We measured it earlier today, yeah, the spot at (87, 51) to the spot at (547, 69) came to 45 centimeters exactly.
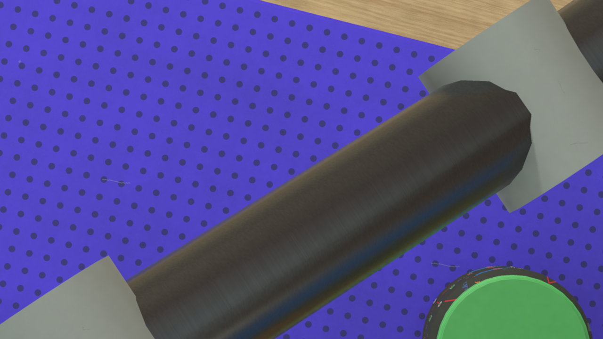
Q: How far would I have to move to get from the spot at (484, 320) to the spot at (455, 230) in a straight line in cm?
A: ~12 centimeters
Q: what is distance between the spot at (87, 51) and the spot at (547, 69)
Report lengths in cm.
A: 45 centimeters
